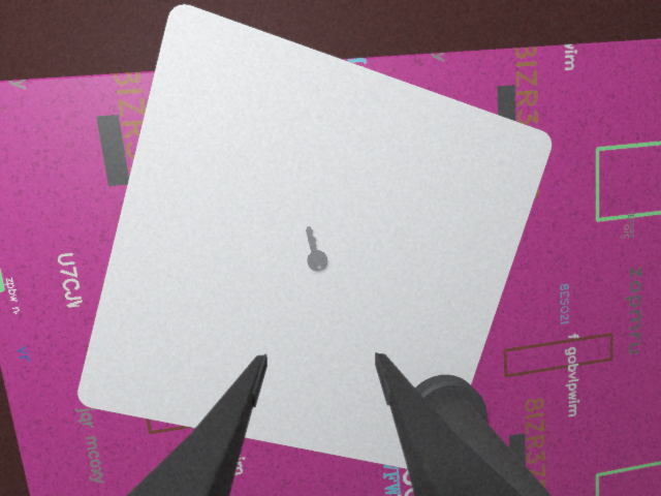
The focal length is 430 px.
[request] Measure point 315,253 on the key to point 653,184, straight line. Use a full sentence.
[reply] Measured in 3D, the distance from point 315,253 on the key to point 653,184 is 38.4 cm.
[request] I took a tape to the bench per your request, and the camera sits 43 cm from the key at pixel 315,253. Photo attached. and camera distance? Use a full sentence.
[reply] The key at pixel 315,253 has a depth from the camera of 43 cm.
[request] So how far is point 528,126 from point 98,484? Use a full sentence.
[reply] A string stretched from point 528,126 to point 98,484 would measure 57.8 cm.
